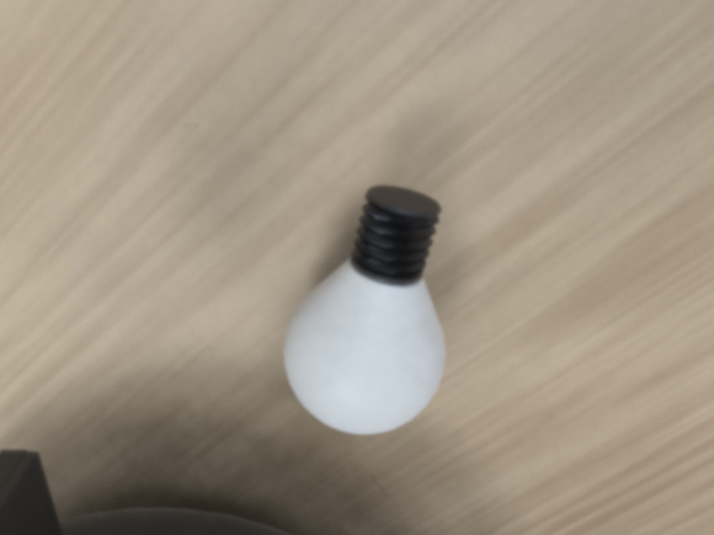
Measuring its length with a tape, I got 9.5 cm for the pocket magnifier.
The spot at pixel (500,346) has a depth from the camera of 13.2 cm.
